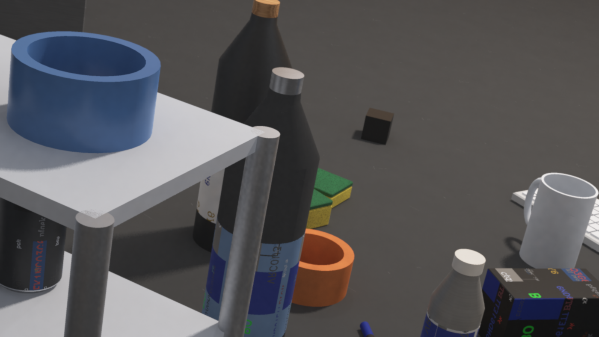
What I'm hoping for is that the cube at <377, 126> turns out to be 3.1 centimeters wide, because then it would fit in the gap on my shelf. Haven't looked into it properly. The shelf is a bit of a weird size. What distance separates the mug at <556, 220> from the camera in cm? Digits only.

134.8

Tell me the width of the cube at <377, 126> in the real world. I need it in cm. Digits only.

4.3

